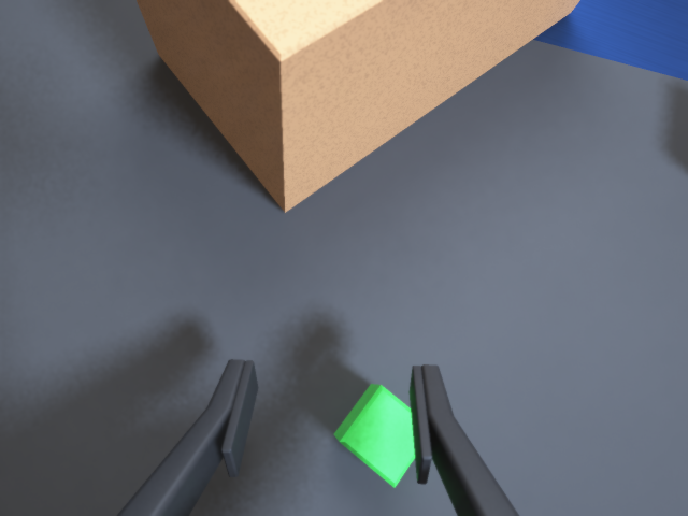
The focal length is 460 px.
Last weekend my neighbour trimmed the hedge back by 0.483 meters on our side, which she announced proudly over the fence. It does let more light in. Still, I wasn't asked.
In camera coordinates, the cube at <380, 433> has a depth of 0.145 meters.
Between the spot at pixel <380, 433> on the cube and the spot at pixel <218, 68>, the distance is 0.119 meters.
